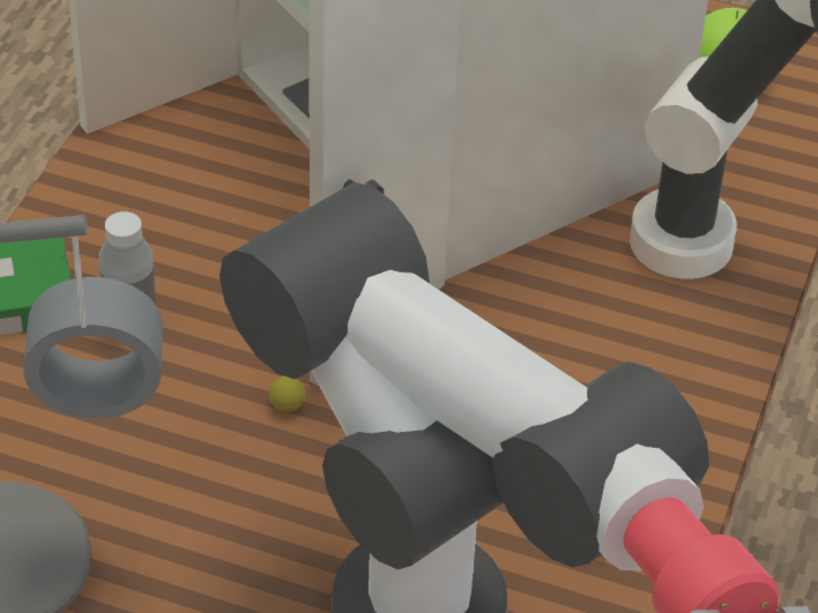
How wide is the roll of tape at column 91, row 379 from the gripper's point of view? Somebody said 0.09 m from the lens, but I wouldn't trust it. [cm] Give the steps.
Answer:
Distance ≈ 160.5 cm
Edges: (25, 345), (160, 350)
Span in the image = √((160 - 25)² + (350 - 345)²) = 135 px
Focal length ≈ 2260 px
Real span = distance · span in the image / focal length = 160.5 · 135 / 2260 = 9.6 cm
